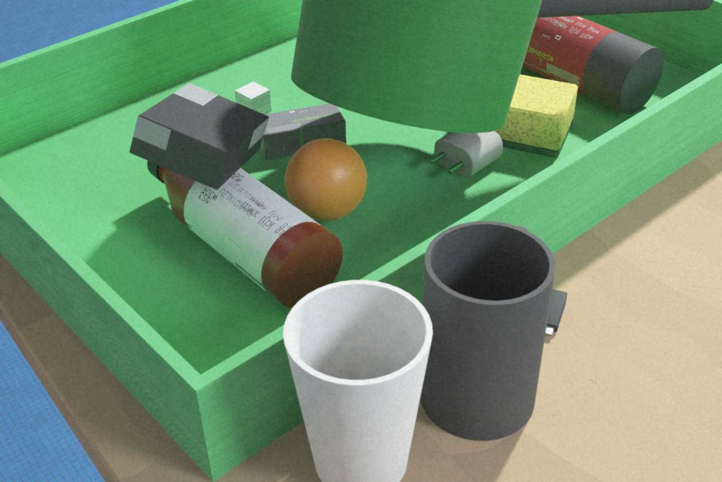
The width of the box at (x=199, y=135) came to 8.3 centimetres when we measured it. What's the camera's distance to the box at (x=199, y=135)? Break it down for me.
Real size: about 8.3 cm, as given
Edges: (144, 111), (251, 156)
Apparent size = sqrt((251 - 144)^2 + (156 - 111)^2) = 116 px
Focal length: about 940 px
Depth = focal length * real size / apparent size = 940 * 8.3 / 116 = 67.3 cm
